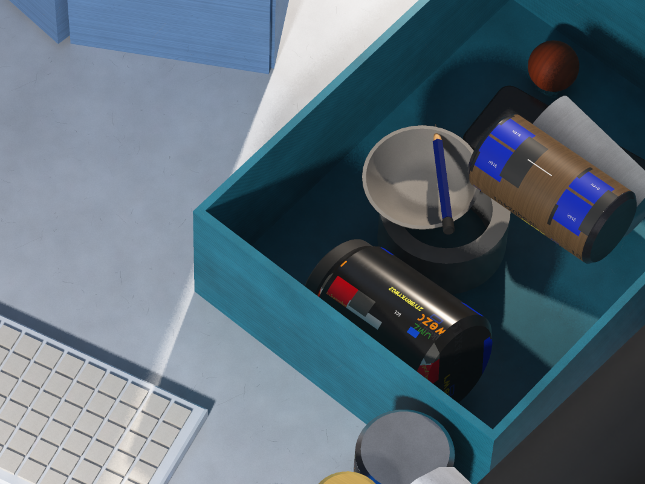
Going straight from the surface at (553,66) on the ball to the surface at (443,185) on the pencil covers 19 cm.
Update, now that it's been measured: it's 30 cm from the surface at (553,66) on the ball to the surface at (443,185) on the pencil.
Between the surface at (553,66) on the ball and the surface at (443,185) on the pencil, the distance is 30 cm.
